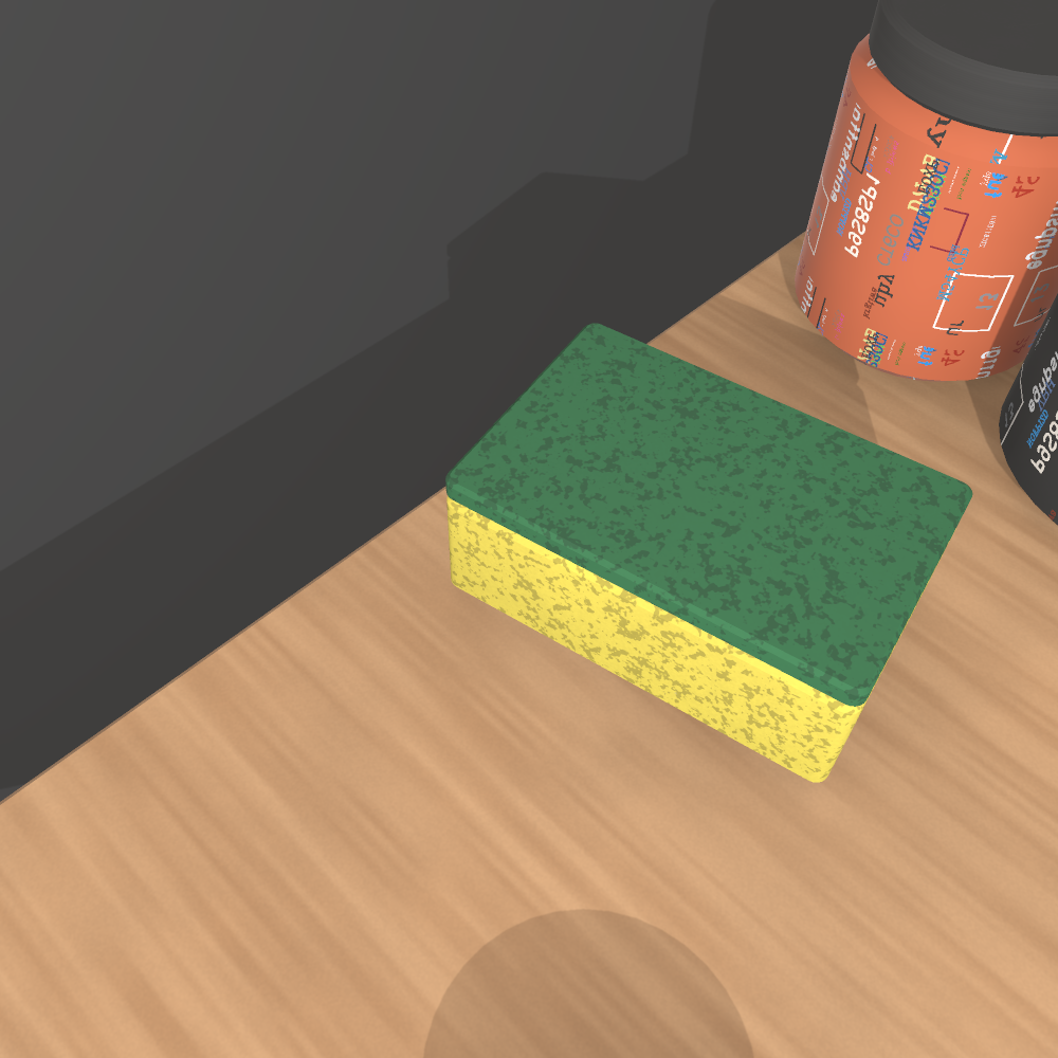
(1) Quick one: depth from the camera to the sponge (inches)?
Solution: 9.2 in
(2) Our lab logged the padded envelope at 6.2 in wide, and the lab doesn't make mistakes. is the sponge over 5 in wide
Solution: No
